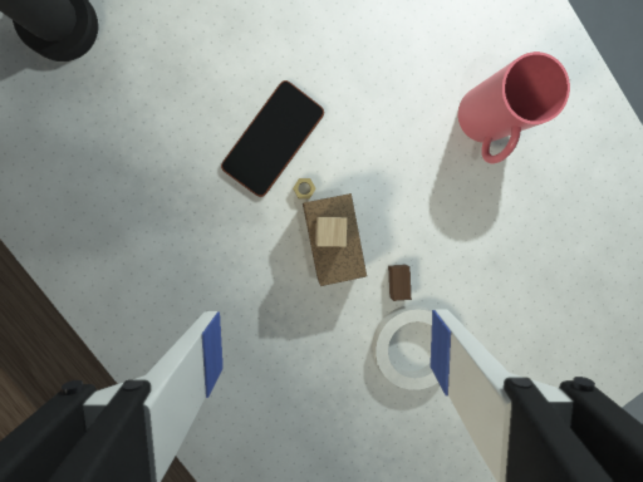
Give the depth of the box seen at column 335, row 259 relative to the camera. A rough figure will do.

49 cm

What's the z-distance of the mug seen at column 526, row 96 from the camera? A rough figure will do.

51 cm

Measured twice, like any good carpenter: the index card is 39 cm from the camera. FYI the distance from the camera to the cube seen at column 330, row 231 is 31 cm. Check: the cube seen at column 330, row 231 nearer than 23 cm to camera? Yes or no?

no

